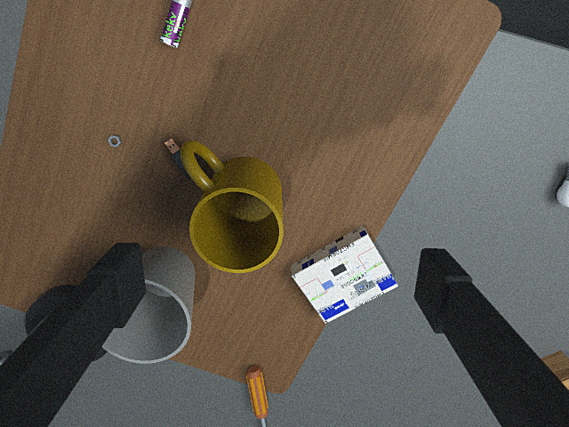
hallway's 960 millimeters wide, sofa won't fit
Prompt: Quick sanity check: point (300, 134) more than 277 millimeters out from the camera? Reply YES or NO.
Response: YES

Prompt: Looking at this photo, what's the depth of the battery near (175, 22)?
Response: Along the camera's viewing axis, the battery near (175, 22) is 301 millimeters out.

